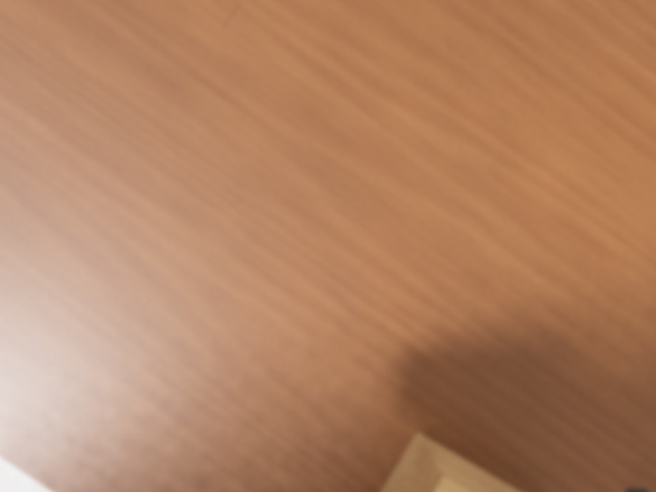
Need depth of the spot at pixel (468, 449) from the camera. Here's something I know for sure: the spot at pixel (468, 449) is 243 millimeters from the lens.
243 millimeters

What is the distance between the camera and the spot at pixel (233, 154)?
240 millimeters

